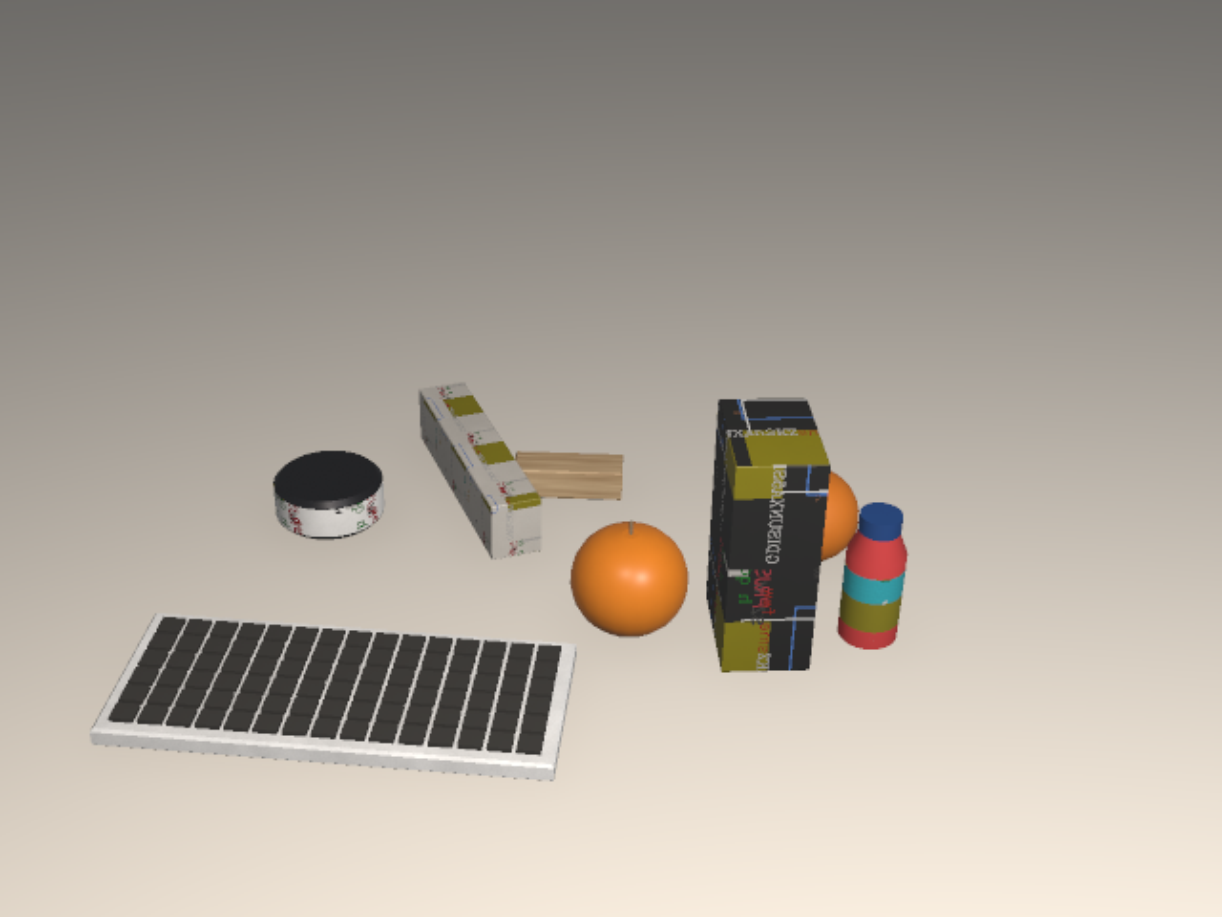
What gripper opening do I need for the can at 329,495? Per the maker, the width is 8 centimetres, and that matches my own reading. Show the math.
True span = 8.0 cm (from the question)
So the width is 8.0 cm.
